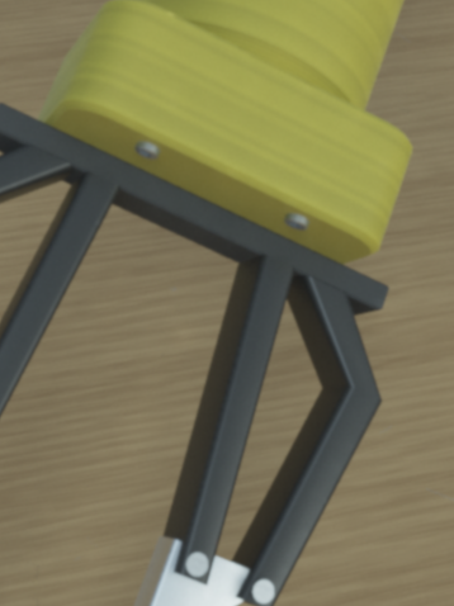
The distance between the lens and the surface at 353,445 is 26.2 cm.
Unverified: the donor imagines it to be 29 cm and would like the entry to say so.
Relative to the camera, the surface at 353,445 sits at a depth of 26.2 cm.
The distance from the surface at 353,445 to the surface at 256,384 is 2.5 cm.
